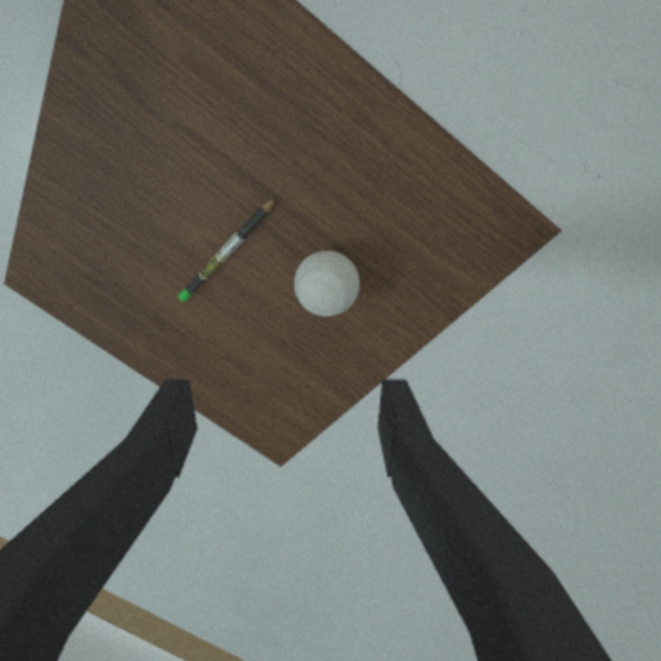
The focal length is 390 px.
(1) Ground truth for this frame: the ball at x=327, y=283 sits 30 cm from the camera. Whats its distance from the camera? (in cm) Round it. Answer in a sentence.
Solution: The z-distance from the camera to the ball at x=327, y=283 is 30 cm.
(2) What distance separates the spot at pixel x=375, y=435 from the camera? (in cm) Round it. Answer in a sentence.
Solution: Relative to the camera, the spot at pixel x=375, y=435 sits at a depth of 45 cm.
